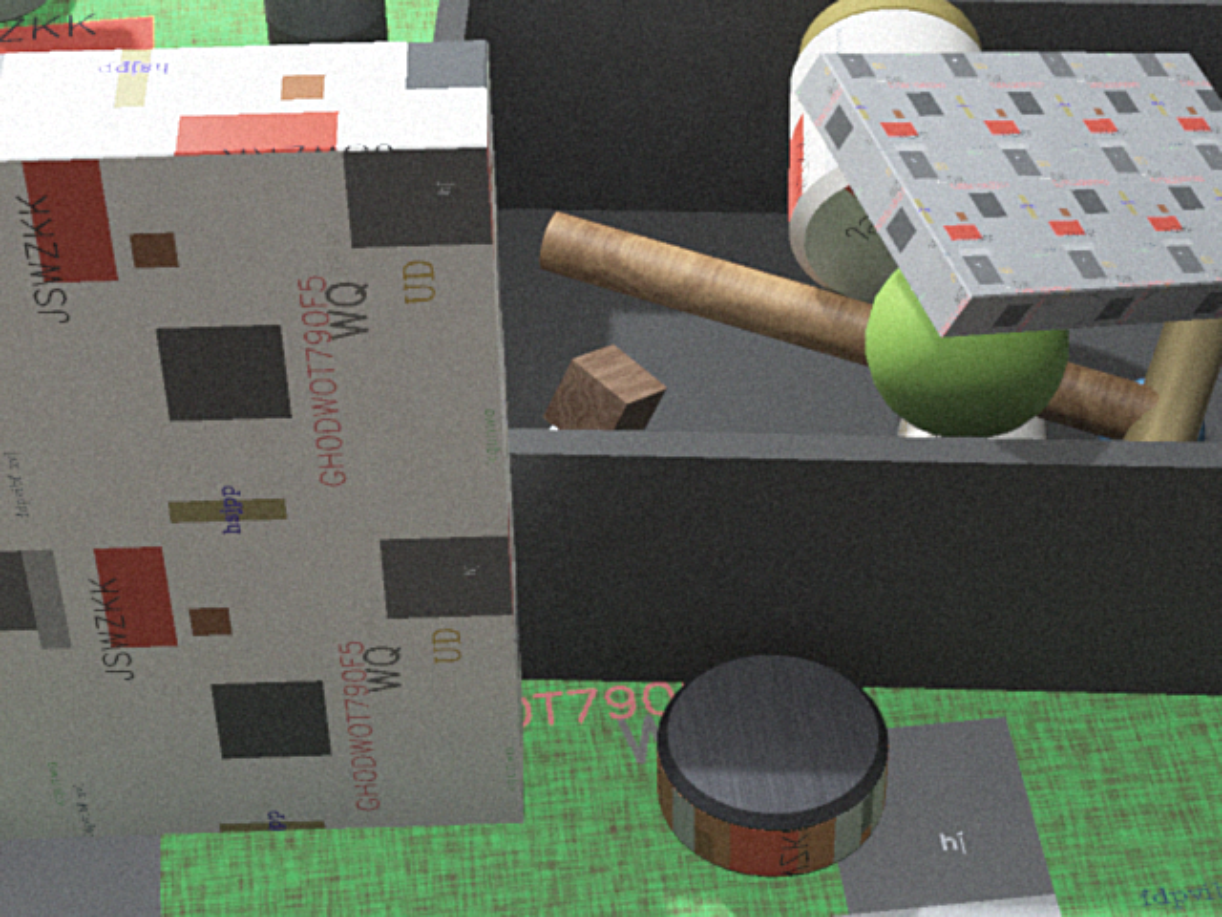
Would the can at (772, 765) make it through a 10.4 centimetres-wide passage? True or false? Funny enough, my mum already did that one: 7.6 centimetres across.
True

